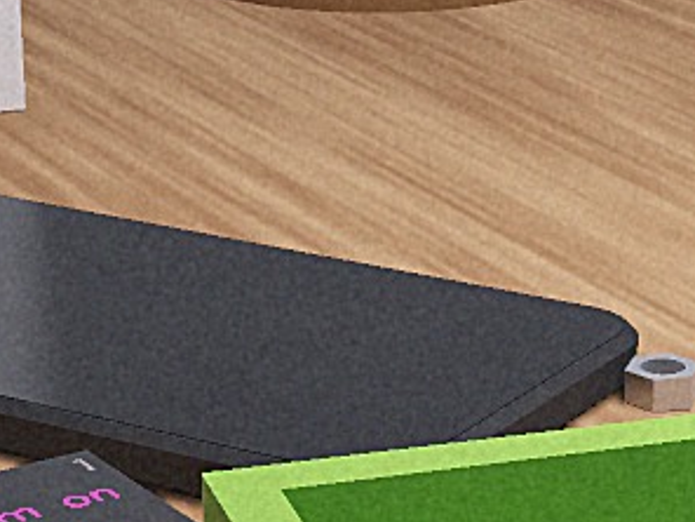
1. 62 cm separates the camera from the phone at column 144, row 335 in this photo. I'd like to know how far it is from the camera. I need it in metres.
0.62
